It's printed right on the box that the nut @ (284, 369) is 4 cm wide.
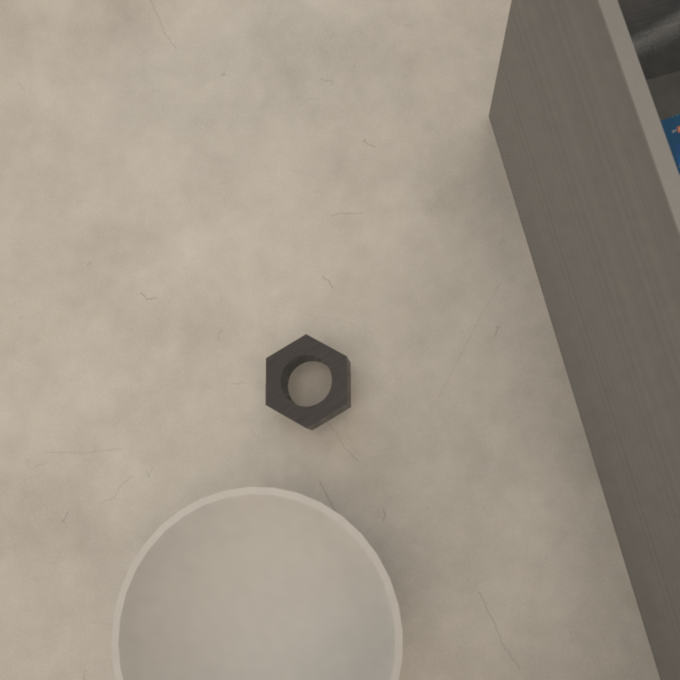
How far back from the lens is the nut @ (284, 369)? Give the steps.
Physical size ≈ 4.0 cm (from the question)
Opposite edges: (266, 359), (350, 405)
Size in pixels = √((350 - 266)² + (405 - 359)²) = 96 px
Focal length ≈ 740 px
Depth = focal length × physical size / size in pixels = 740 × 4.0 / 96 = 30.8 cm
